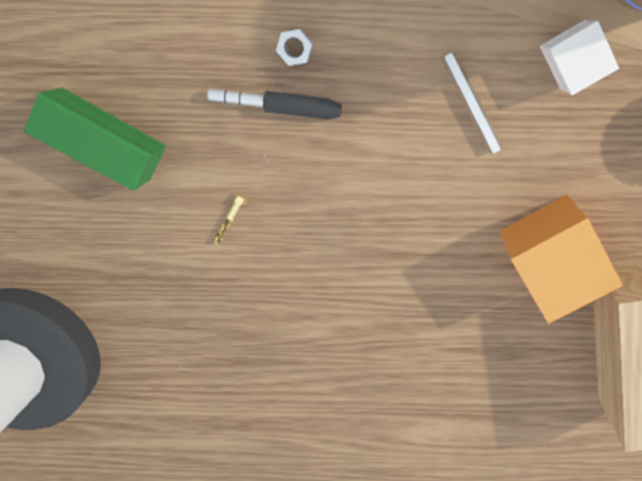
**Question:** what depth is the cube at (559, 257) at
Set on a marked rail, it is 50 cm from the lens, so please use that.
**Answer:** 50 cm

